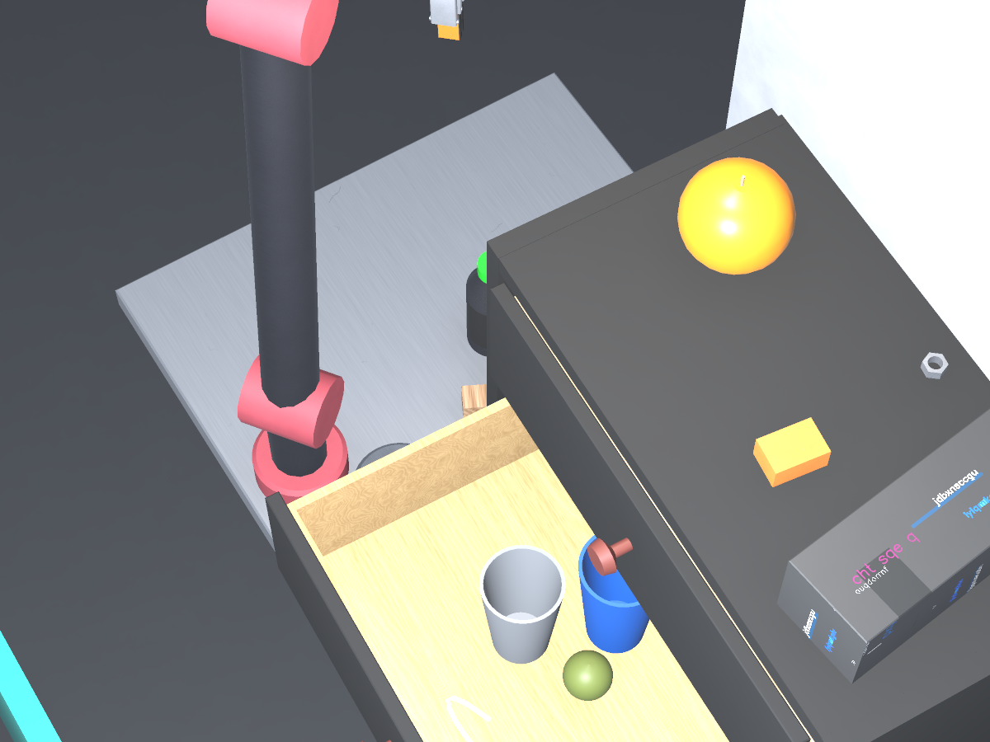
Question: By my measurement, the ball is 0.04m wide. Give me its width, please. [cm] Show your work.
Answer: Actual size = 4.0 cm, as given
Answer: 4.0 cm
